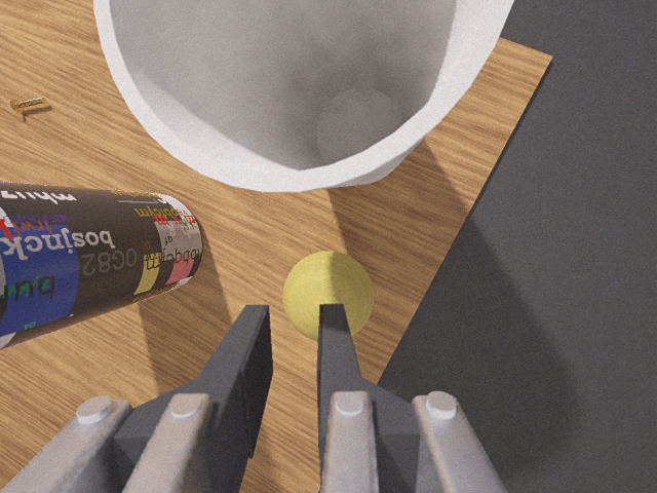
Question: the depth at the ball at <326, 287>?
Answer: Its depth is about 12.3cm.

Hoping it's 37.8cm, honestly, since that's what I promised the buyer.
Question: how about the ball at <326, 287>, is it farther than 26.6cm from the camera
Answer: no

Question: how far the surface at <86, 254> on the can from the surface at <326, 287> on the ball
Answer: I'd say 8.2cm.

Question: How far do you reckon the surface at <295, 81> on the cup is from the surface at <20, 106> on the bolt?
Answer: It comes to 17.8cm.

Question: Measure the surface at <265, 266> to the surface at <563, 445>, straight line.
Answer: My estimate is 16.6cm.

